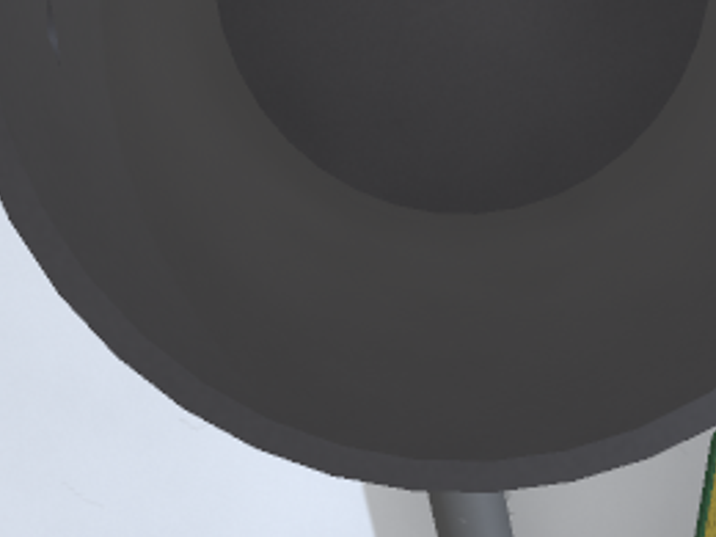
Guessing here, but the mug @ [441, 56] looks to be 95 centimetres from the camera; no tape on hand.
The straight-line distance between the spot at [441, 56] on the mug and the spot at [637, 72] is 3 centimetres.
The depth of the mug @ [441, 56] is 21 centimetres.
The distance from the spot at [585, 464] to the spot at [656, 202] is 7 centimetres.
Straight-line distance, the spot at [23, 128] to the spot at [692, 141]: 10 centimetres.
